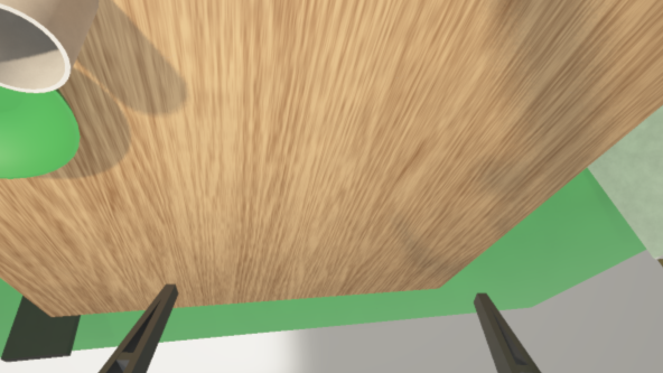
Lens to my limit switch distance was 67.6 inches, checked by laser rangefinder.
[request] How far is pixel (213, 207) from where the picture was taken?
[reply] Pixel (213, 207) sits 22.1 inches from the camera.
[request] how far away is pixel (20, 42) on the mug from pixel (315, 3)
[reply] Pixel (20, 42) on the mug and pixel (315, 3) are 9.4 inches apart.
